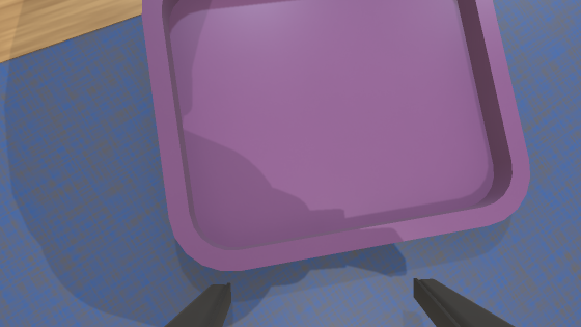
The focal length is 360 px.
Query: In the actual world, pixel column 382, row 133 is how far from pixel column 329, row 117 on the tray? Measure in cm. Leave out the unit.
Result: 2.4
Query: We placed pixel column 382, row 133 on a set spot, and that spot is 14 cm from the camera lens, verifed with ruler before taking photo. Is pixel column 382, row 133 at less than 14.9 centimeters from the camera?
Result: Yep
